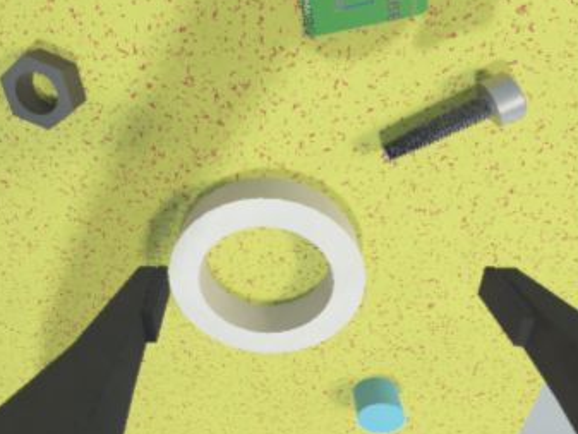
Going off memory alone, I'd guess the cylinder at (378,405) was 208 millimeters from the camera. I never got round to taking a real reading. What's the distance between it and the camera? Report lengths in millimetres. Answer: 300 millimeters.
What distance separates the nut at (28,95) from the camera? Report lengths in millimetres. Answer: 198 millimeters.
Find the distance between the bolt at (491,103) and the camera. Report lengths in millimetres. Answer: 199 millimeters.
